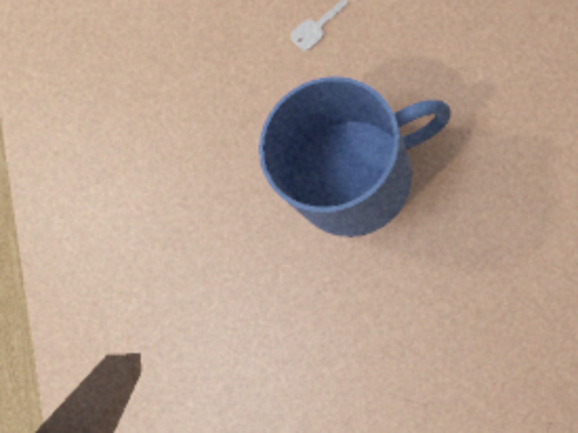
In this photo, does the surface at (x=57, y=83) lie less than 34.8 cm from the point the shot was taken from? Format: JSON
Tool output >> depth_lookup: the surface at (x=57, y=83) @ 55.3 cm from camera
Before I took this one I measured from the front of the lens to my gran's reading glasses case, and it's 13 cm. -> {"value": false}
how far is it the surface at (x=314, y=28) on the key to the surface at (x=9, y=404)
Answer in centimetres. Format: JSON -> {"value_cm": 123.5}
